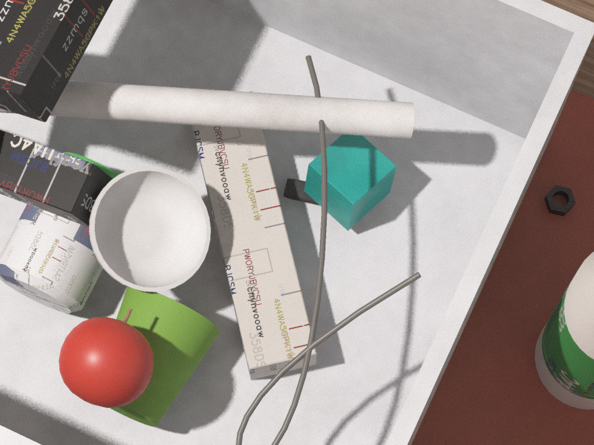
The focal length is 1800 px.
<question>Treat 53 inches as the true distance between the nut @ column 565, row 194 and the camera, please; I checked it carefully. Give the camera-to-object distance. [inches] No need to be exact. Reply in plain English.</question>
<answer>No need to estimate: it's 53 inches.</answer>
